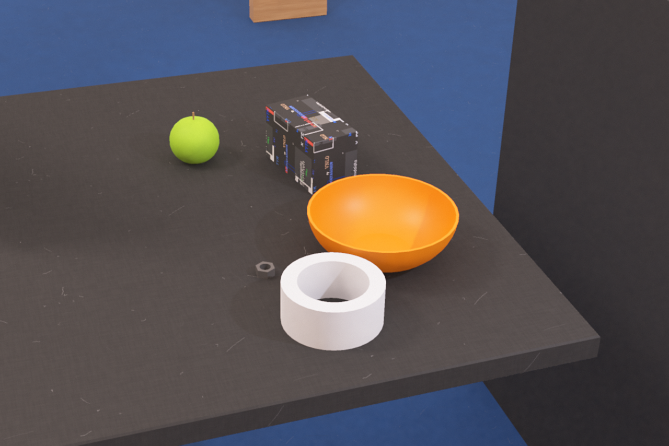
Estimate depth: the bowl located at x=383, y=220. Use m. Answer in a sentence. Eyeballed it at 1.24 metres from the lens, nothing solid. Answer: Seen from the camera, the bowl located at x=383, y=220 lies at a depth of 1.38 metres.
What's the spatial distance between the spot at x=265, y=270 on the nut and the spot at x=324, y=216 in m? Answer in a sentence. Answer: The vector from the spot at x=265, y=270 on the nut to the spot at x=324, y=216 has a length of 0.11 metres.
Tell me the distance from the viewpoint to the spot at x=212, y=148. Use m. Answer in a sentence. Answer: The spot at x=212, y=148 is at a depth of 1.48 metres.
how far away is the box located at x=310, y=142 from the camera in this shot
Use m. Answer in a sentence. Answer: The box located at x=310, y=142 sits 1.41 metres from the camera.
